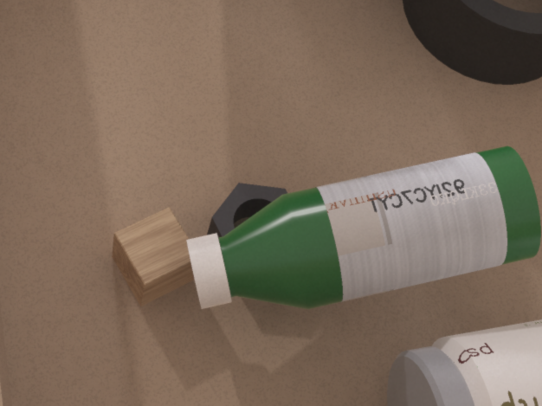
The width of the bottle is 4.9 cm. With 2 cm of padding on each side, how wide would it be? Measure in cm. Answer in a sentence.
That comes to 8.9 cm.
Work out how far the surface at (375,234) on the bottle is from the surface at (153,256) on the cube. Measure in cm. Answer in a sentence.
I get 9.9 cm.
